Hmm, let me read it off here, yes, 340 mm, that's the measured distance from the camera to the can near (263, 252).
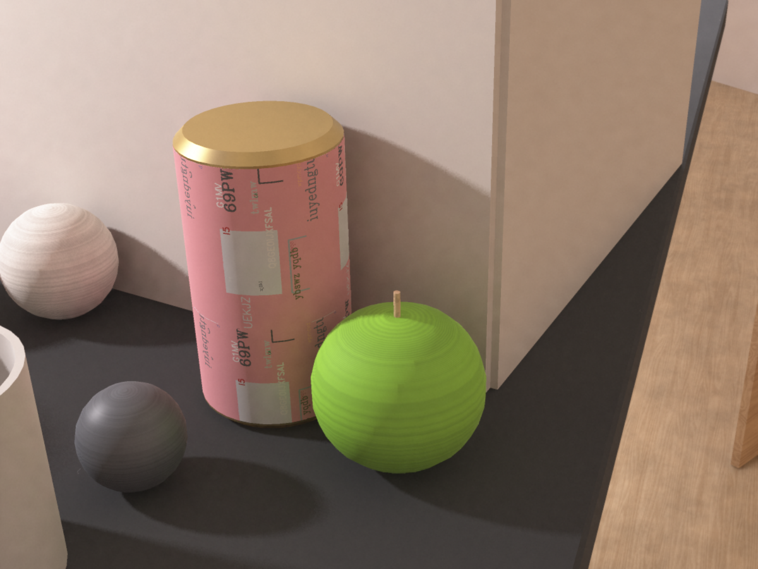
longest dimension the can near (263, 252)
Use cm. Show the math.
Distance from the camera = 34.0 cm (your figure)
Edges: (255, 101), (284, 426)
Size in pixels = sqrt((284 - 255)^2 + (426 - 101)^2) = 326 px
Focal length: about 1060 px
Actual size = distance from the camera * size in pixels / focal length = 34.0 * 326 / 1060 = 10.5 cm
